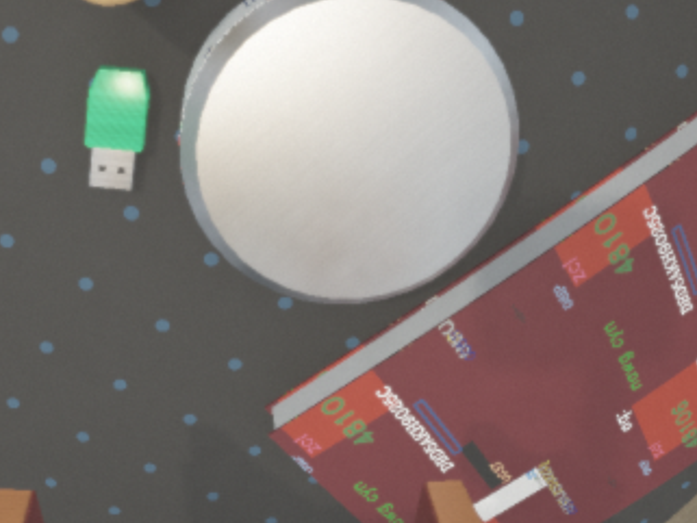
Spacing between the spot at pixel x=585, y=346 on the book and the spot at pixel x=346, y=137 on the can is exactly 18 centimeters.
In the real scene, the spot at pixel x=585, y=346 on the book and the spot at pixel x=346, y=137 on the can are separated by 18 centimeters, point to point.
